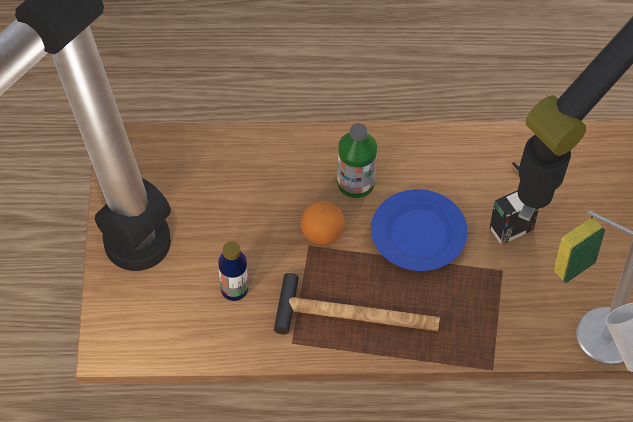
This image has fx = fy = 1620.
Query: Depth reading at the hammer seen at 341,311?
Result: The camera is 9.3 feet from the hammer seen at 341,311.
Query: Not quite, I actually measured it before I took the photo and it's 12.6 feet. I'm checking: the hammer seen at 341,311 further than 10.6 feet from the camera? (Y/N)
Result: Y
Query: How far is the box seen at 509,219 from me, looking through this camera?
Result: The camera is 12.8 feet from the box seen at 509,219.
